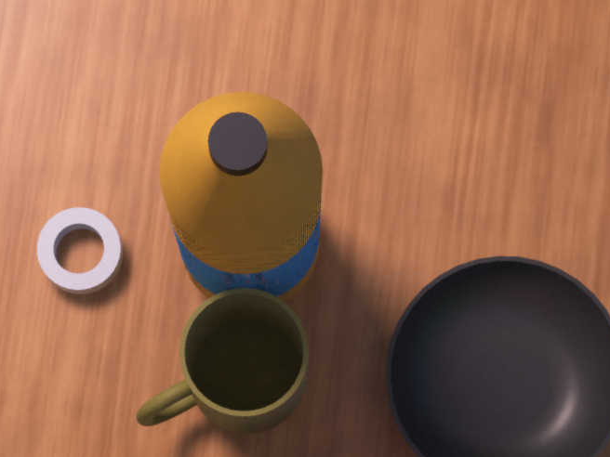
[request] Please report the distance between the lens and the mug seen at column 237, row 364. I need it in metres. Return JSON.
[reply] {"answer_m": 1.48}
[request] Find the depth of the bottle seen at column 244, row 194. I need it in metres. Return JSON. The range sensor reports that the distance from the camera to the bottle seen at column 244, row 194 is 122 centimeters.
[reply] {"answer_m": 1.22}
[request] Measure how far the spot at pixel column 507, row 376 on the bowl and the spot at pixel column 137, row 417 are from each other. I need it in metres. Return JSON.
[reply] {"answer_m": 0.24}
